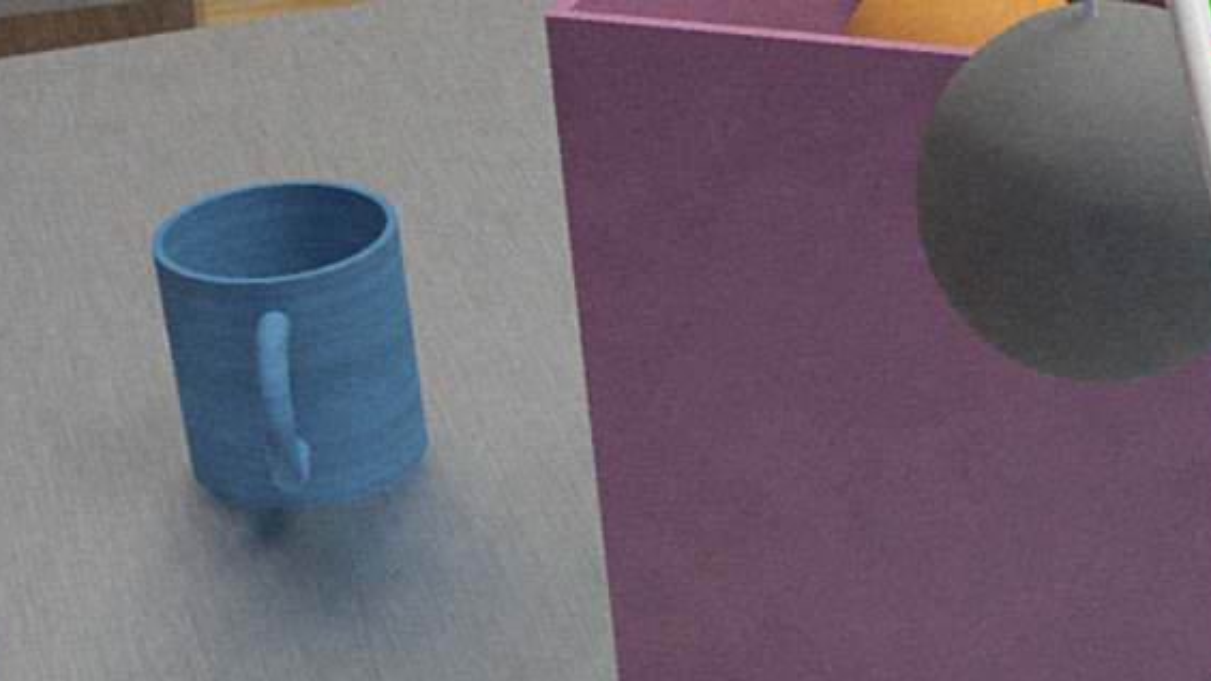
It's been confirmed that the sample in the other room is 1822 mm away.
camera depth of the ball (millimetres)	596
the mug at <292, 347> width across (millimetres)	73
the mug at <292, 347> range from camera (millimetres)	1086
